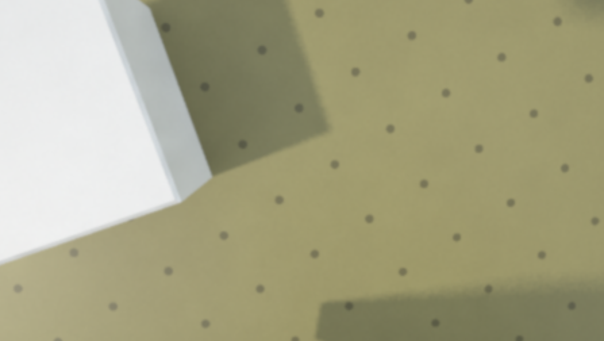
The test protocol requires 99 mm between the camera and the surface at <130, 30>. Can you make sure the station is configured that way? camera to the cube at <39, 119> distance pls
79 mm or so.
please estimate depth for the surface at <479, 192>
Looks like 116 mm.
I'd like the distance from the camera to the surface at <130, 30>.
It's roughly 88 mm from the lens.
